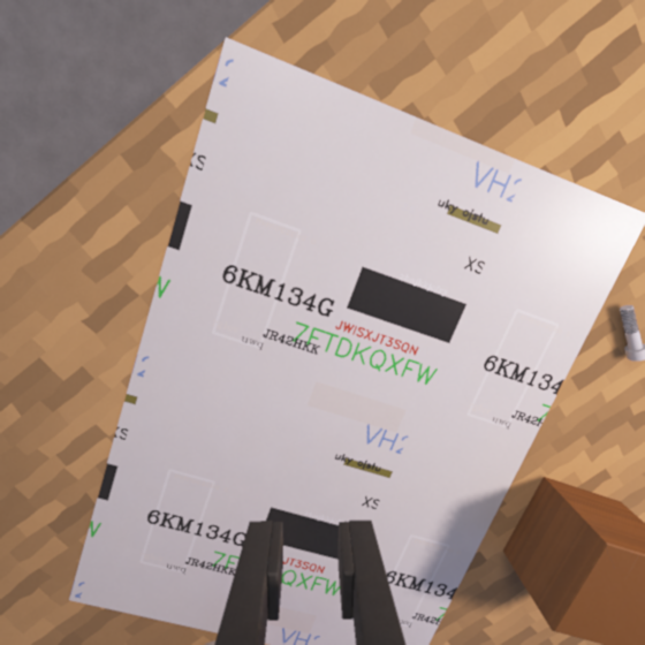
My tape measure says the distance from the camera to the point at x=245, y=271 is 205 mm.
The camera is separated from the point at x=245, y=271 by 205 mm.
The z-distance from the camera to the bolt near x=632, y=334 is 218 mm.
